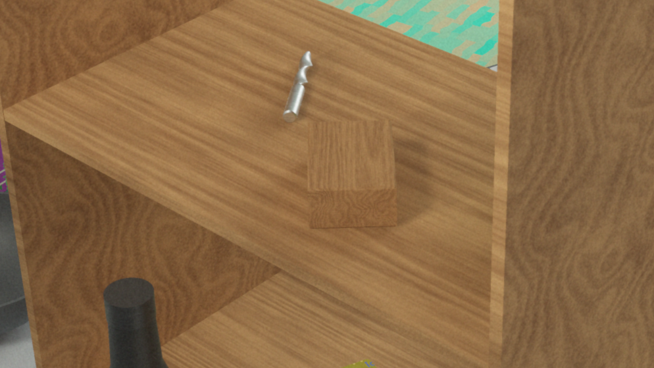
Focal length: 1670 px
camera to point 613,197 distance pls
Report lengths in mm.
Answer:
878 mm
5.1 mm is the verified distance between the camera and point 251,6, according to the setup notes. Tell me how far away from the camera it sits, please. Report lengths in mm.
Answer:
I think there's been a mix-up: it looks like 1216 mm, not 5.1 mm.
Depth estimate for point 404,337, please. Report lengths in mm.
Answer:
1307 mm
